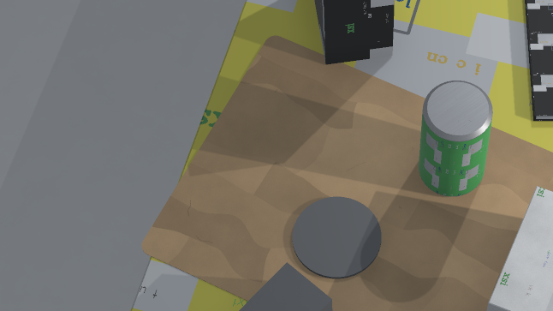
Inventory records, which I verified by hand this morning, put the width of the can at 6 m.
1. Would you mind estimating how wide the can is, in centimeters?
That 6 m doesn't fit this picture. I'd estimate 6 centimeters.
